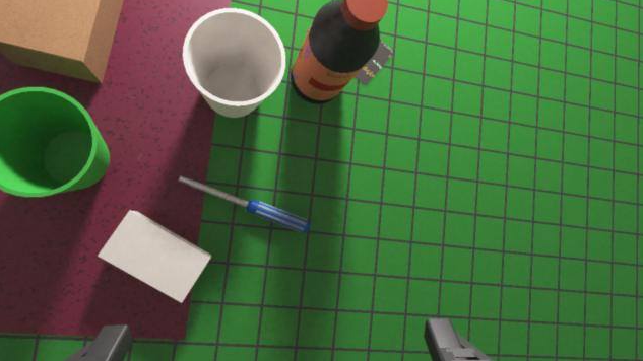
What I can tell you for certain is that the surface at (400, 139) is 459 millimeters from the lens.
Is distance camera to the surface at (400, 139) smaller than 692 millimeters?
yes
